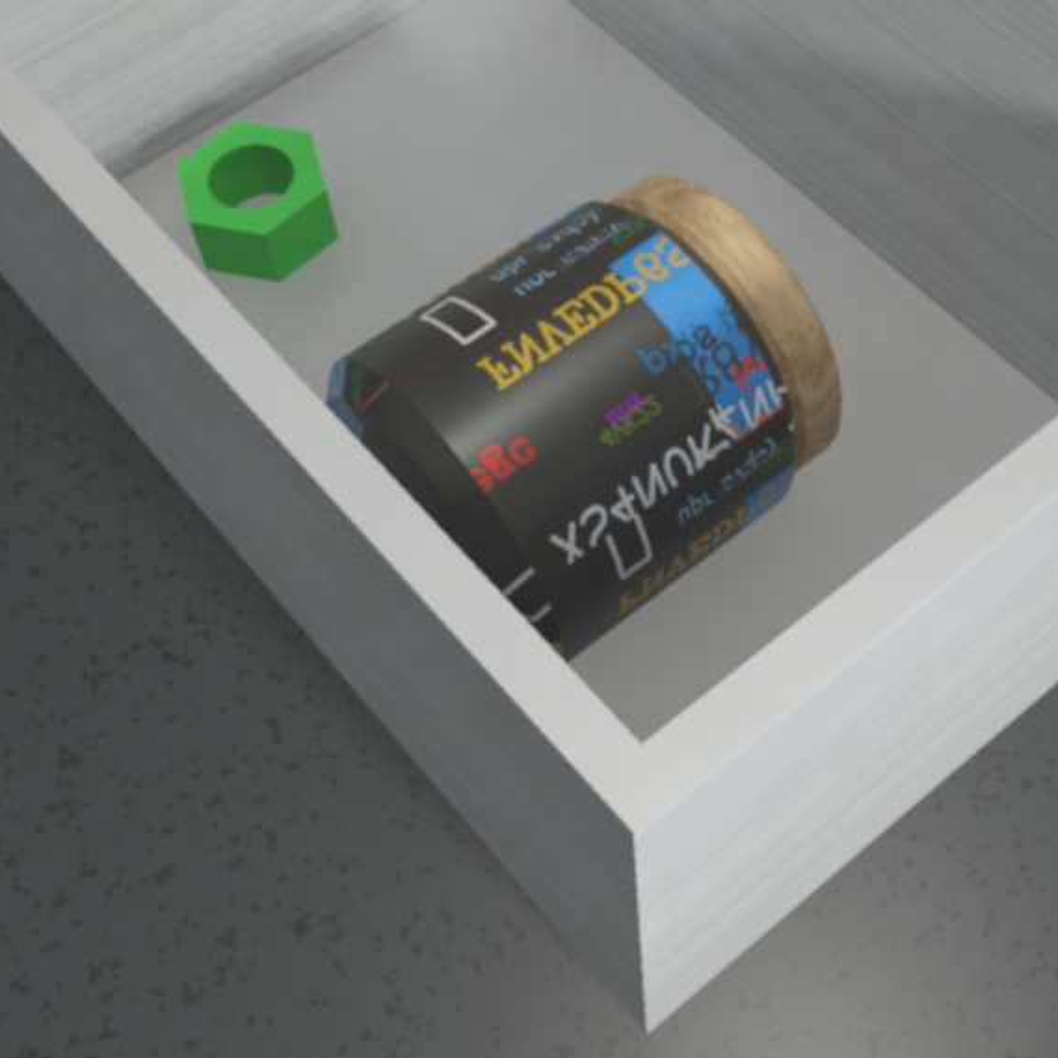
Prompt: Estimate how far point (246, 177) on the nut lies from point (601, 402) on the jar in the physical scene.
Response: 184 millimetres

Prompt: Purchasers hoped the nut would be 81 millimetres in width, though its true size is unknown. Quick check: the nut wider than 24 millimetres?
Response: yes

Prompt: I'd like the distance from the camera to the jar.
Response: 353 millimetres

